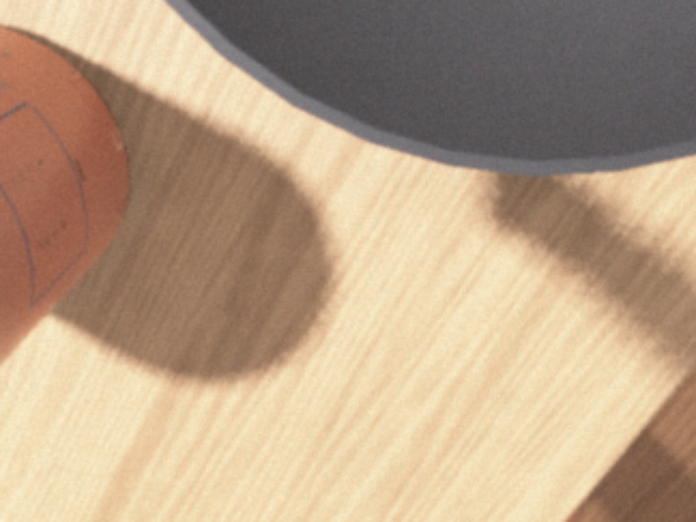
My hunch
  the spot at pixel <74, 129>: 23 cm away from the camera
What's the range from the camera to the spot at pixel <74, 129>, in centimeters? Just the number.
19.7
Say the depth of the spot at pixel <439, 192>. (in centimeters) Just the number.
21.8
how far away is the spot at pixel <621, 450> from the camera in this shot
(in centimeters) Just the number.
24.3
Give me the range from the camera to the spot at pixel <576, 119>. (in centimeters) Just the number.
17.1
